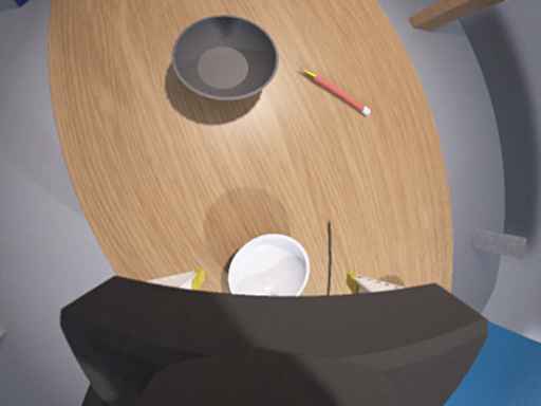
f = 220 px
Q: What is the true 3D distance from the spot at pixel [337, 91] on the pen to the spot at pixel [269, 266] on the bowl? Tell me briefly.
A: Roughly 25 centimeters.
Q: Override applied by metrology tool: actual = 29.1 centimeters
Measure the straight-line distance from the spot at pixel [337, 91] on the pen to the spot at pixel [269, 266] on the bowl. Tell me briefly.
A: The stated value is 29.1 centimeters.
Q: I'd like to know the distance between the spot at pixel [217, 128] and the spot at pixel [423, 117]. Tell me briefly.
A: Straight line: 46.5 centimeters.
